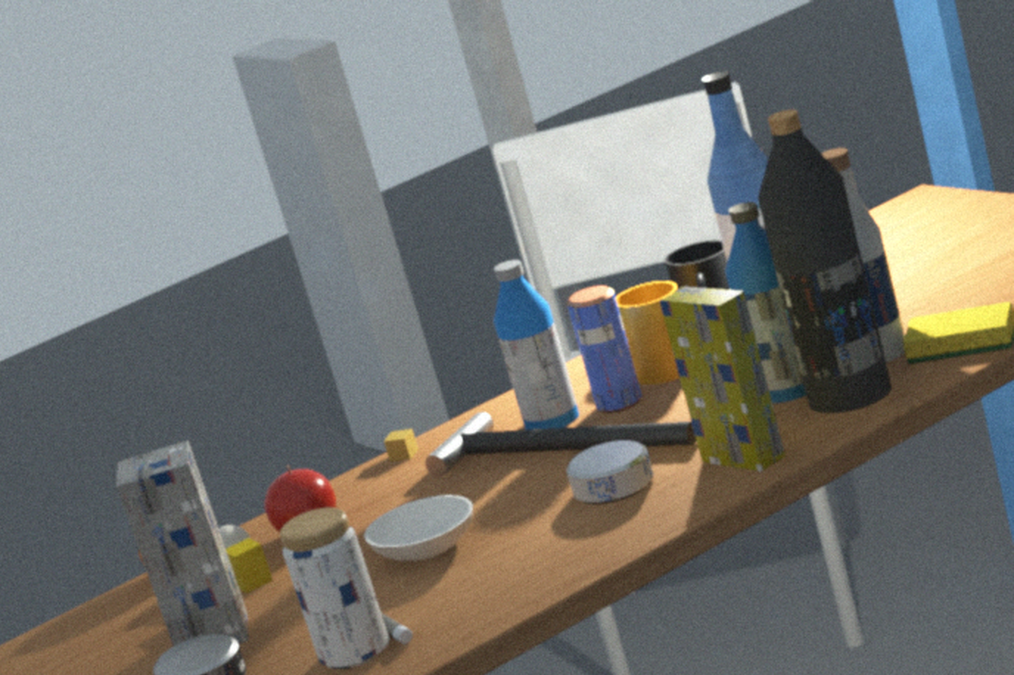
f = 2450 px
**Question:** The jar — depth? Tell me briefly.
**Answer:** 7.4 feet.

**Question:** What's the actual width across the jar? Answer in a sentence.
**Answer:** It measures about 0.2 feet.

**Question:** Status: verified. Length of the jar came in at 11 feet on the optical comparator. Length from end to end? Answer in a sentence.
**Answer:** I think there's been a mix-up: it looks like 0.5 feet, not 11 feet.

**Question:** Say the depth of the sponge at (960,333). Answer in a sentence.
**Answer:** It's roughly 8.4 feet from the lens.

